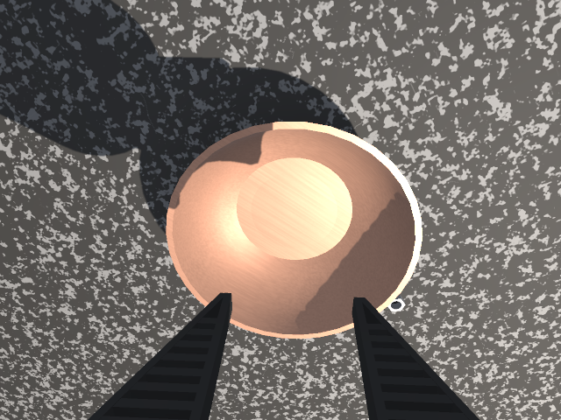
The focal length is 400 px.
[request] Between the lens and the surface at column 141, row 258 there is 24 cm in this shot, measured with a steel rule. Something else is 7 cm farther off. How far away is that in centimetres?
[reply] 31
